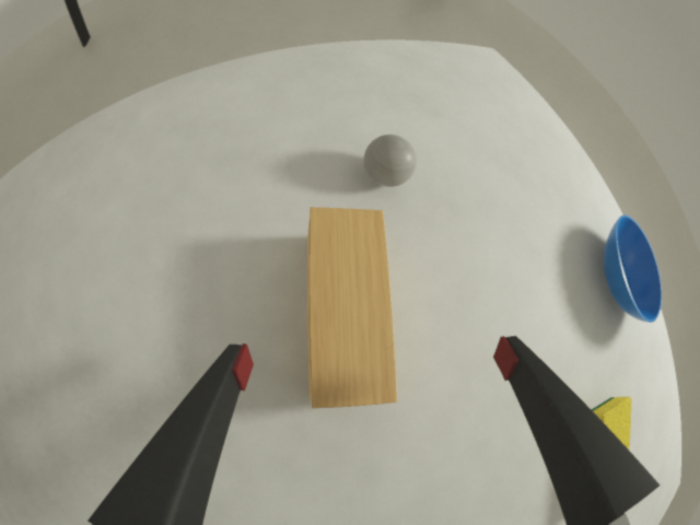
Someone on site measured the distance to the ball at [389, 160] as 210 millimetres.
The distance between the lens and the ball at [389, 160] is 210 millimetres.
